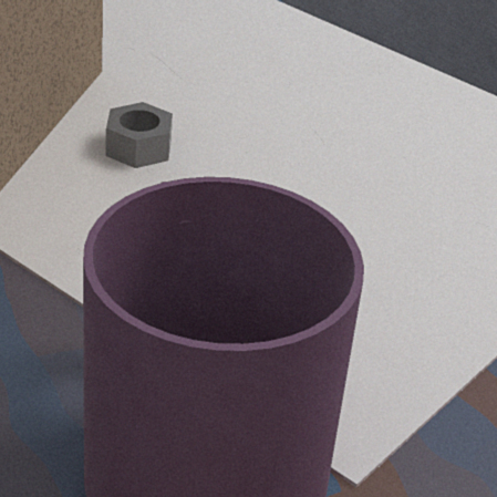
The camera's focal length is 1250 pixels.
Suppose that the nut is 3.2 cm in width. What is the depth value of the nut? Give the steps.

Physical size = 3.2 cm, as given
Endpoints: (106, 135), (171, 135)
Apparent size = 171 − 106 = 65 px
Distance = focal length × physical size ÷ apparent size = 1250 × 3.2 ÷ 65 = 61.5 cm
